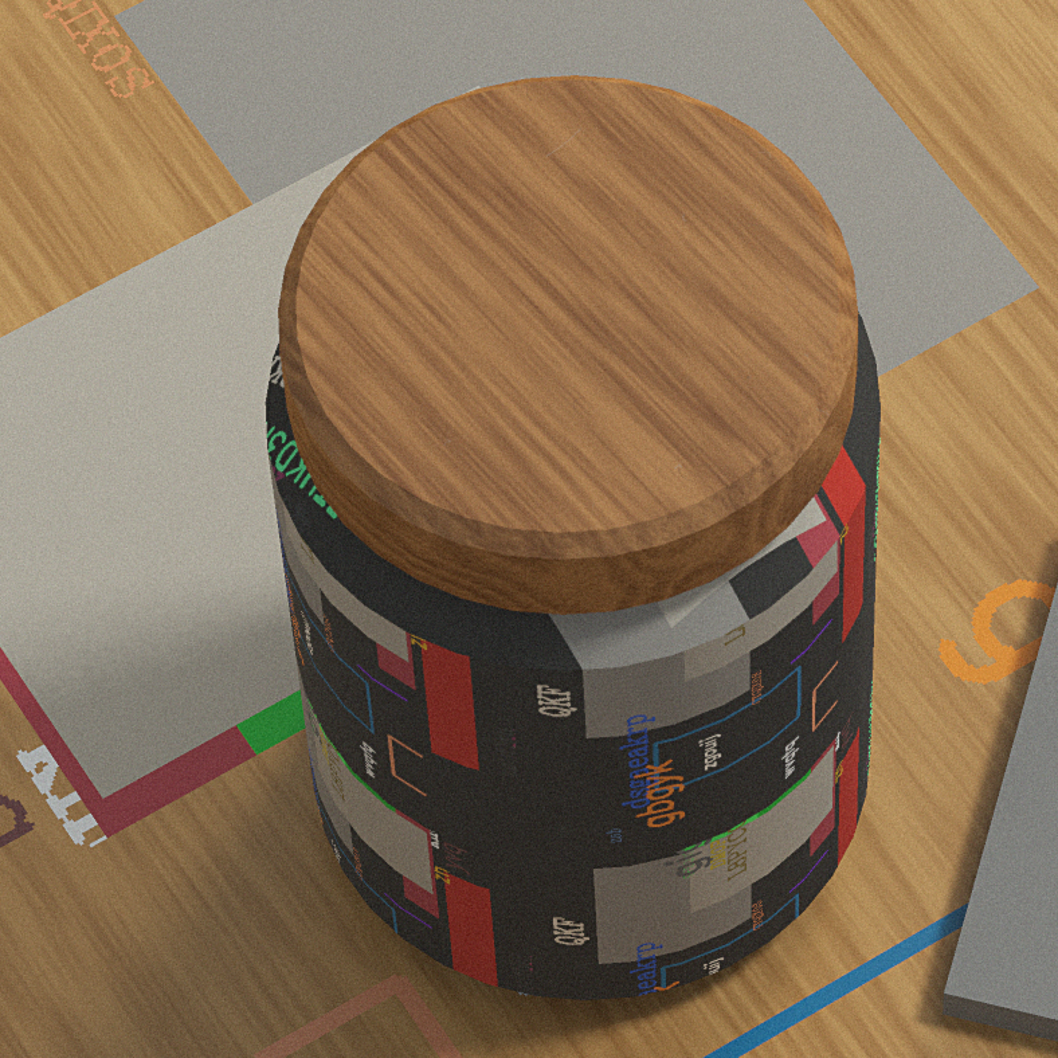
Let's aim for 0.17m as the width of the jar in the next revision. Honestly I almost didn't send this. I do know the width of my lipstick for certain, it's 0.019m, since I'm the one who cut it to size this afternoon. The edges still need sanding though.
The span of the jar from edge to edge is 0.064m.
